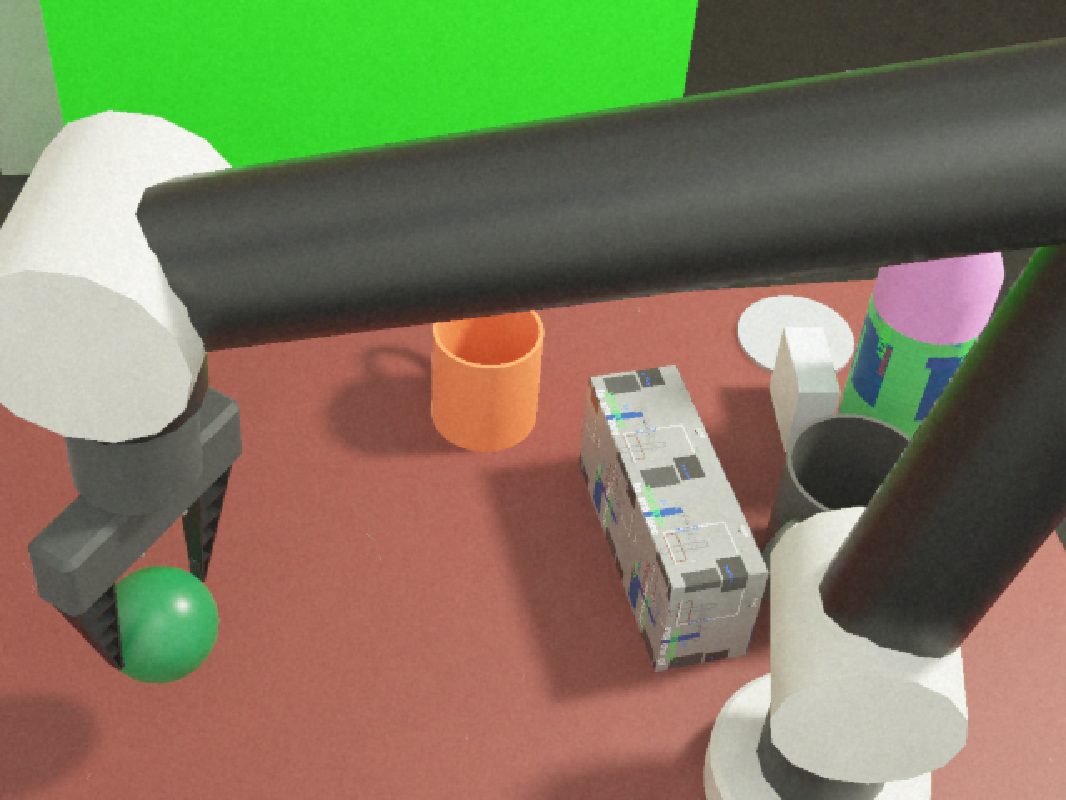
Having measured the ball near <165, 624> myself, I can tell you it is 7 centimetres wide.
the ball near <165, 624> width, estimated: 7 centimetres
